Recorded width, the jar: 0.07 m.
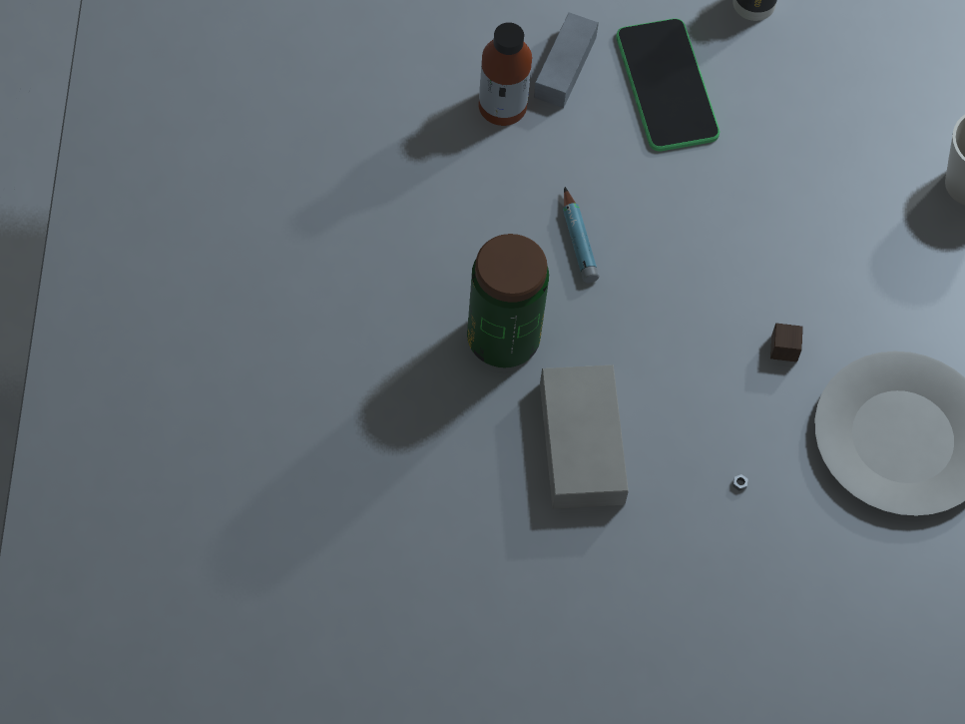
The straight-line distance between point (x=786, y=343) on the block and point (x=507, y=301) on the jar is 0.3 m.
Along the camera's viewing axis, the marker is 2.26 m out.
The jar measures 0.07 m across.
